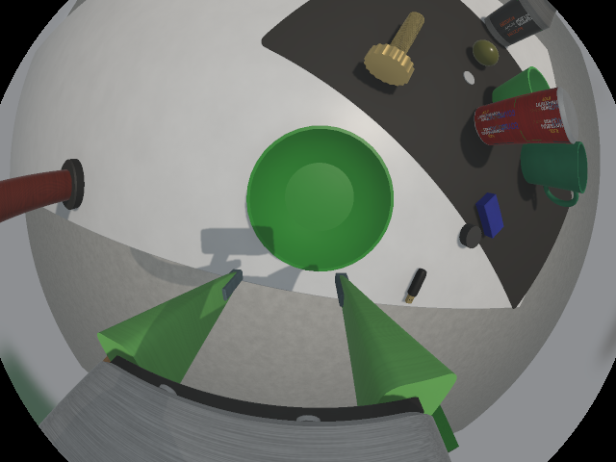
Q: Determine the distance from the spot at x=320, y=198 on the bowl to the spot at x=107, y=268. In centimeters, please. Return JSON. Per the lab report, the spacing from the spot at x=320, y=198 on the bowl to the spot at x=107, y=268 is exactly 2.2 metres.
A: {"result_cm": 220}
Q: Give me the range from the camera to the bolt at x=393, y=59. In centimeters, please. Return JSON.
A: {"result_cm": 15.2}
